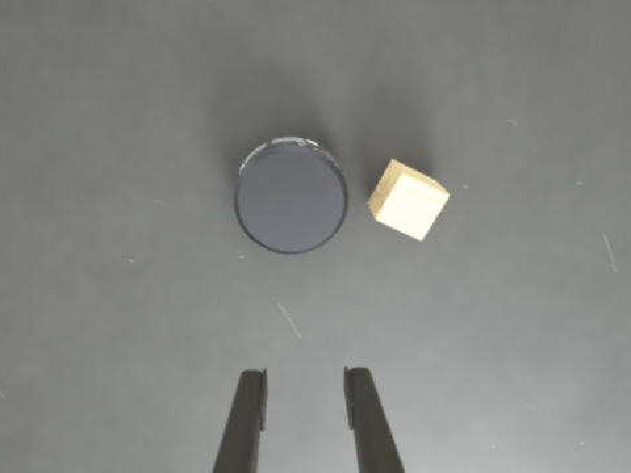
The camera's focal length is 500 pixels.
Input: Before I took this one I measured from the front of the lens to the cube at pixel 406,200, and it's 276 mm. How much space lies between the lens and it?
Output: From what you told me, 276 mm.
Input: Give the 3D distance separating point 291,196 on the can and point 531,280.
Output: I get 174 mm.
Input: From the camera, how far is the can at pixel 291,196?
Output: The camera is 275 mm from the can at pixel 291,196.
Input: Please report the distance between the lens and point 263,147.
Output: The camera is 276 mm from point 263,147.
